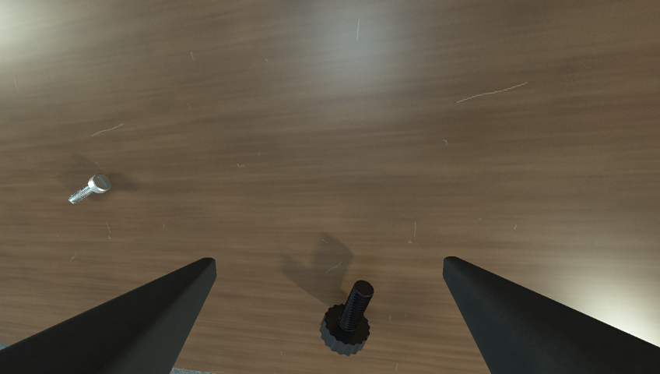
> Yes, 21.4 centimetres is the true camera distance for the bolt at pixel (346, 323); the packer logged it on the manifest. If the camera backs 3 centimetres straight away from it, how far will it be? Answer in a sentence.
Going by the figure you gave, it's 24.4 centimetres.
